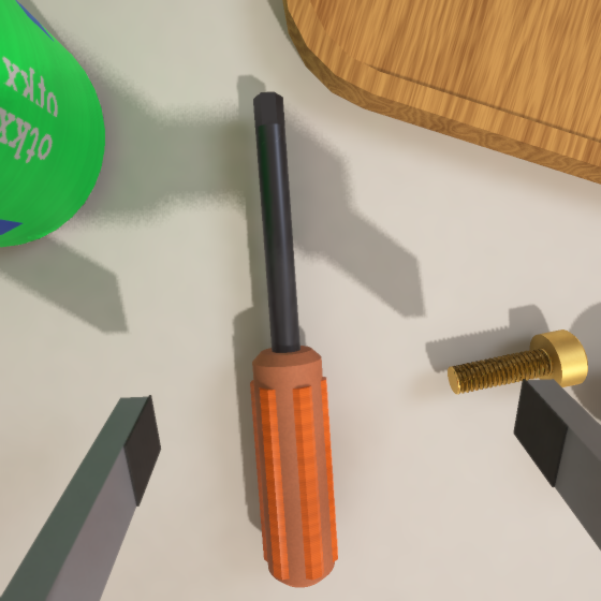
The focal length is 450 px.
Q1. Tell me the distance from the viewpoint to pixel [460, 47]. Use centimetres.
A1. 15.3 cm

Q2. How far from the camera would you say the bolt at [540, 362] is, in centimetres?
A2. 15.1 cm

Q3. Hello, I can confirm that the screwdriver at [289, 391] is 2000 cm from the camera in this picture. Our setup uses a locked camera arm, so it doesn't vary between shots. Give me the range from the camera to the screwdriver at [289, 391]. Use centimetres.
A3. It looks closer to 13.9 cm, so I'd double-check that 2000 cm.

